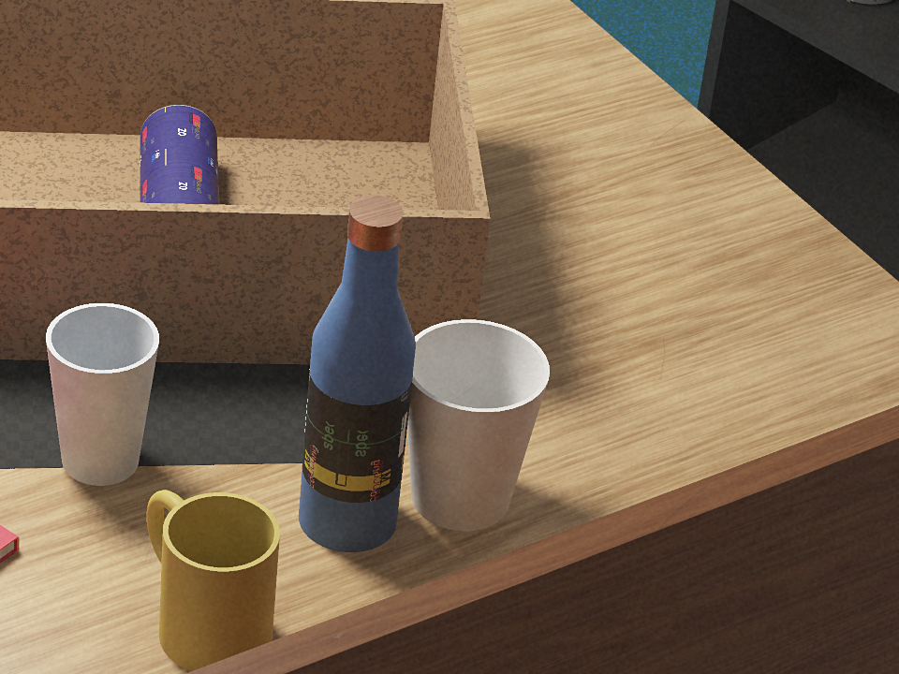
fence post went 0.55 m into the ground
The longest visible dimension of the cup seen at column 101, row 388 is 0.11 m.
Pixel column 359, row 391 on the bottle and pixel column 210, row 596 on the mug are 0.15 m apart.
